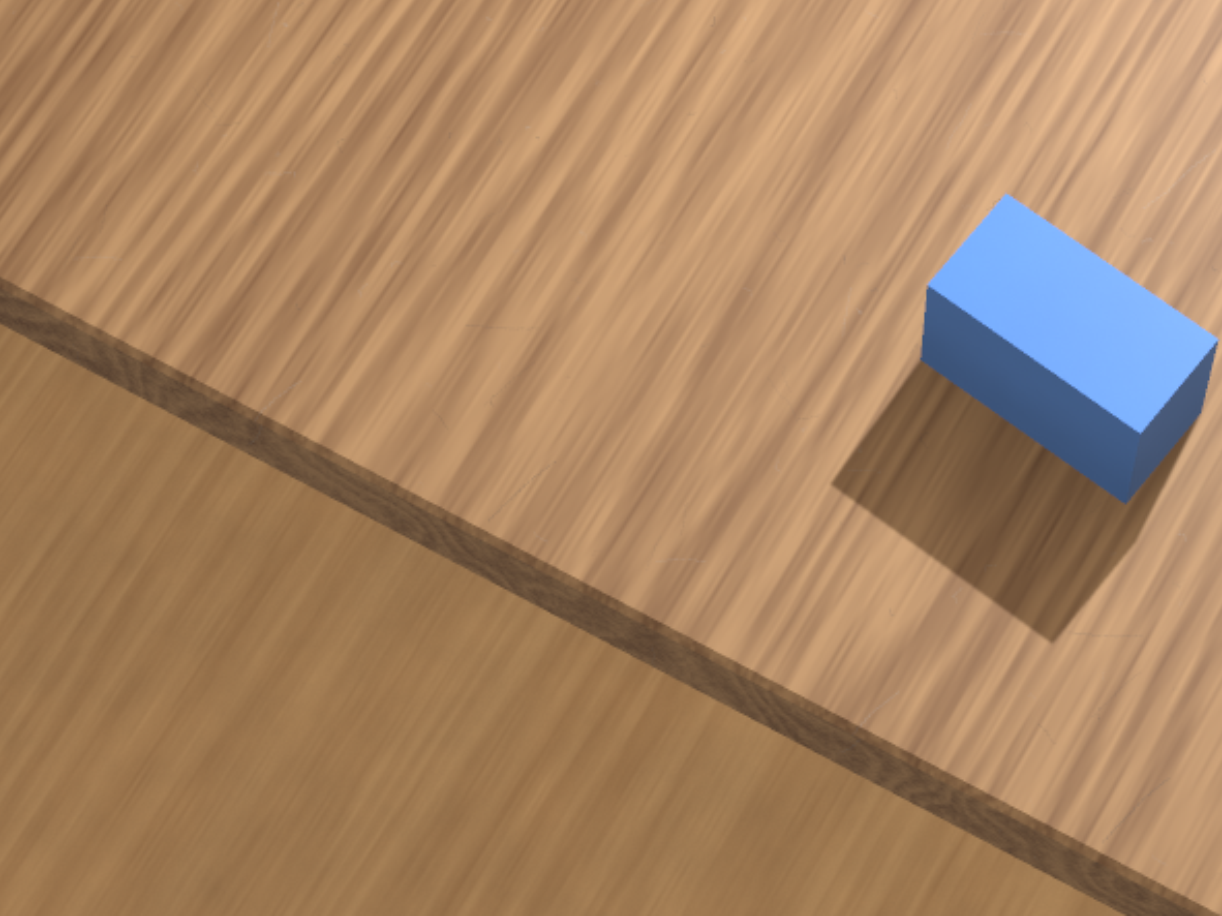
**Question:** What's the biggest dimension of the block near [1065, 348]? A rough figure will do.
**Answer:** 7 cm

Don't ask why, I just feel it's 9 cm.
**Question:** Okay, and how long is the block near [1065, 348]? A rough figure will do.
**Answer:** 7 cm

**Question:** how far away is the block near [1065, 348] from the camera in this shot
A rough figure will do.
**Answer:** 104 cm

